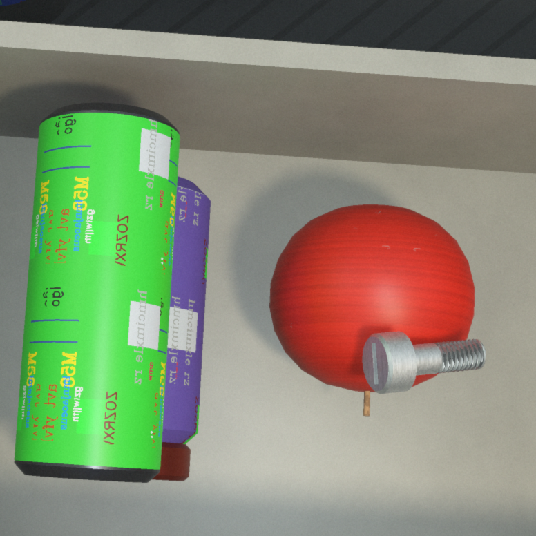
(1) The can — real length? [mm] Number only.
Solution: 133
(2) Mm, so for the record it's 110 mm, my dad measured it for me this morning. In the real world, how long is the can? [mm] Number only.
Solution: 110
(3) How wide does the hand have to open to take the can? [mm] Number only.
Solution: 43
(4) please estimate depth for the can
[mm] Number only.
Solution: 334
